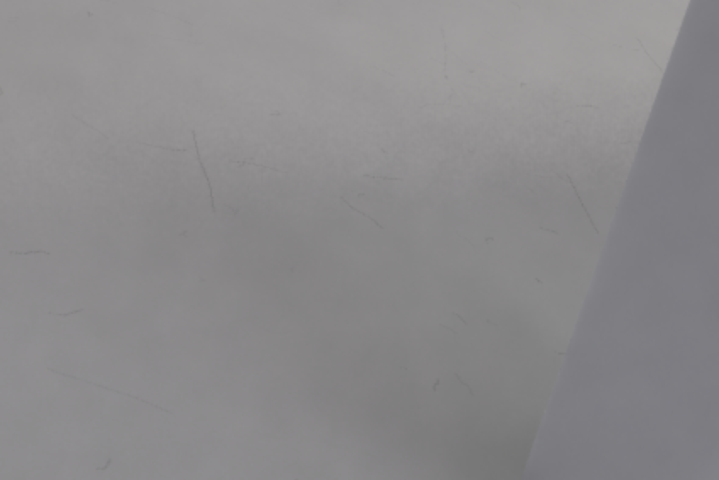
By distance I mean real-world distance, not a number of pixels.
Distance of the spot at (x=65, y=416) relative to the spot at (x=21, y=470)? 1.8 centimeters
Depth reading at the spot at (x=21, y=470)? 29.9 centimeters
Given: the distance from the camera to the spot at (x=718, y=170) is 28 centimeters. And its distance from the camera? 28 centimeters
